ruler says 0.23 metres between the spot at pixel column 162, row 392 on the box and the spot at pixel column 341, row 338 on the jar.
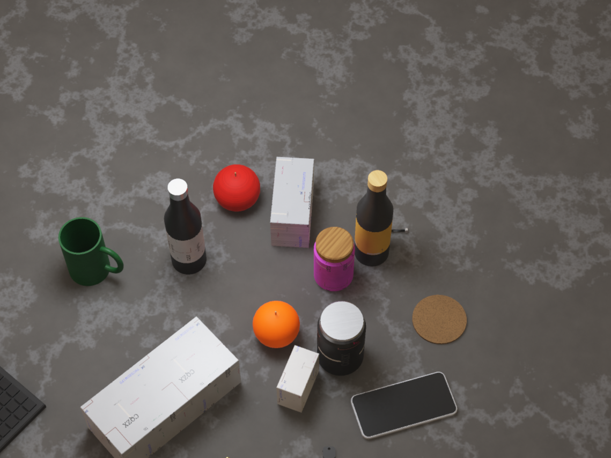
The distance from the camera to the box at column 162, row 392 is 1.6 metres.
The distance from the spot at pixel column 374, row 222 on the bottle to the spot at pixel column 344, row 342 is 0.17 metres.
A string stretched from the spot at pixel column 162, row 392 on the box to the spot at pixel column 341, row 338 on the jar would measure 0.23 metres.
